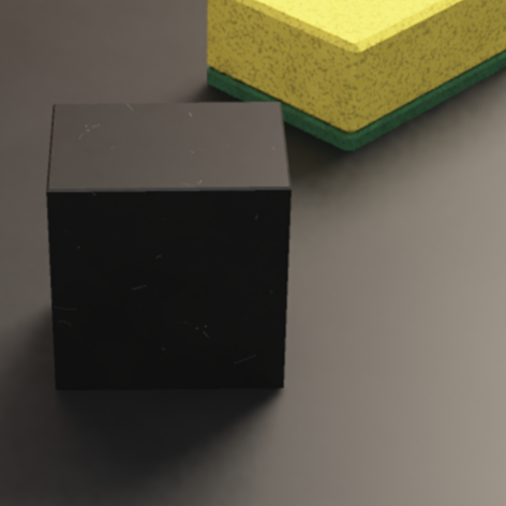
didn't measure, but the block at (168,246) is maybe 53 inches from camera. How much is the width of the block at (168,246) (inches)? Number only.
2.3
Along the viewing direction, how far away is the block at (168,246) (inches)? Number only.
17.9
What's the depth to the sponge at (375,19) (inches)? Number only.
22.3
